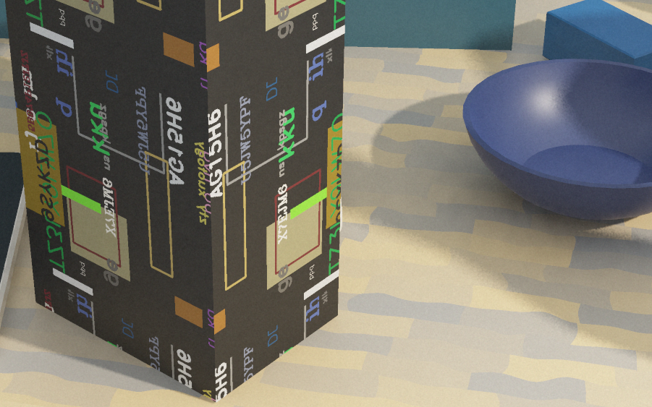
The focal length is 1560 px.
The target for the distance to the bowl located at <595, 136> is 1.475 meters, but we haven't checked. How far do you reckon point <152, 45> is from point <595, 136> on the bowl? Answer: 0.272 meters
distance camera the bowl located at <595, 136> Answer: 0.694 meters
